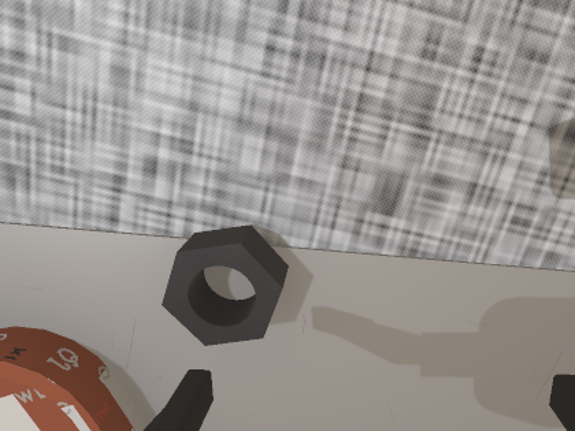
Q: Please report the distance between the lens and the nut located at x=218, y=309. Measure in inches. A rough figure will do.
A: I'd estimate 7 inches.
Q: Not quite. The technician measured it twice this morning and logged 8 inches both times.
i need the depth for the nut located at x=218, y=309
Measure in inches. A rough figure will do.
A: It's 8 inches away.
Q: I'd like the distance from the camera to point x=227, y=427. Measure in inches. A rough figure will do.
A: 9 inches from the camera.
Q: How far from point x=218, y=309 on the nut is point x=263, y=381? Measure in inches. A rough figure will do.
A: It comes to 2 inches.
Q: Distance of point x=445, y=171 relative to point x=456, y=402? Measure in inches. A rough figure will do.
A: Straight line: 5 inches.
